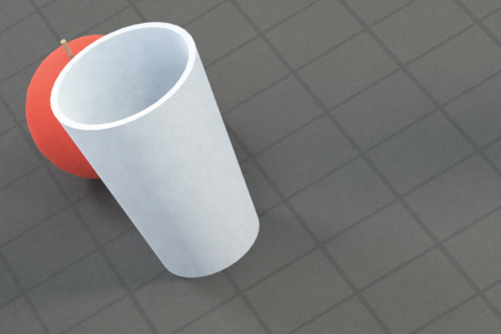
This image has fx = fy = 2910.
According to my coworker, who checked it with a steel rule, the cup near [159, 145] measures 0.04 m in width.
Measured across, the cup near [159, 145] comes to 0.04 m.
